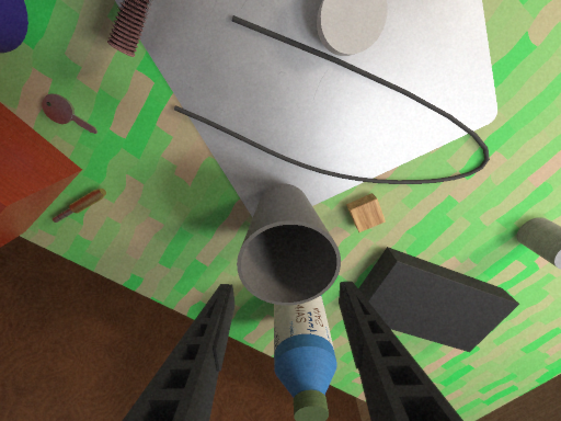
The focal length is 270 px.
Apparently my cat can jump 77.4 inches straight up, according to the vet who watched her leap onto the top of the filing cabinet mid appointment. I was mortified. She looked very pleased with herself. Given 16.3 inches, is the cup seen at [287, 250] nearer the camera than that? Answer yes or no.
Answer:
yes
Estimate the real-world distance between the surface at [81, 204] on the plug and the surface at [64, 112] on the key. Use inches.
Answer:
3.6
